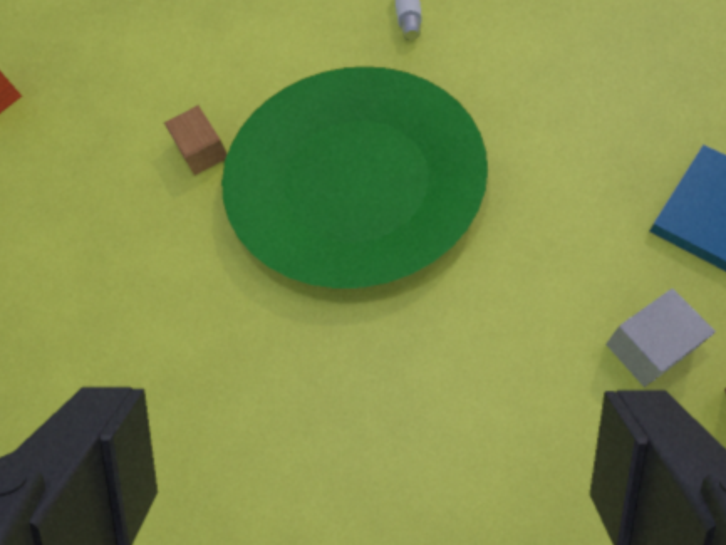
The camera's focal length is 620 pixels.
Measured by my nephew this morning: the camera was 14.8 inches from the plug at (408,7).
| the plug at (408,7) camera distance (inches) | 14.8 |
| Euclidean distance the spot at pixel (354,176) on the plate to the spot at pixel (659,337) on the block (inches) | 6.8 |
